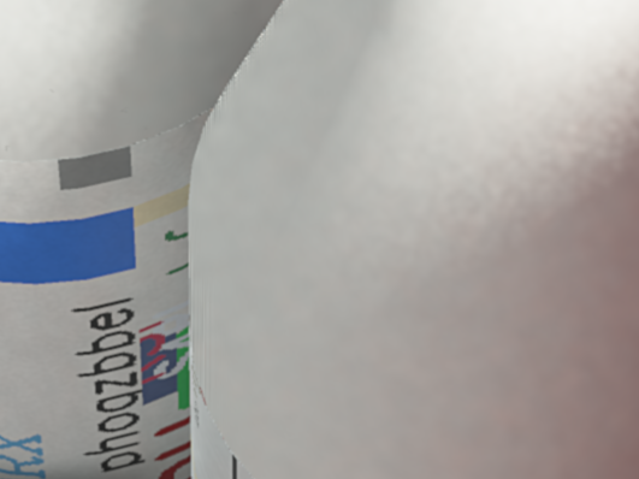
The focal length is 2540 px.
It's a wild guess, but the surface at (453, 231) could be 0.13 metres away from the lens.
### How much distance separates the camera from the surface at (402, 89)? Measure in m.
In camera coordinates, the surface at (402, 89) has a depth of 0.22 metres.

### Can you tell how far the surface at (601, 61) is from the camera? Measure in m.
The surface at (601, 61) is at a depth of 0.214 metres.

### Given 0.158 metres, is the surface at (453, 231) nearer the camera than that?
no

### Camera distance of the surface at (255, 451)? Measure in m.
The range from the camera to the surface at (255, 451) is 0.26 metres.

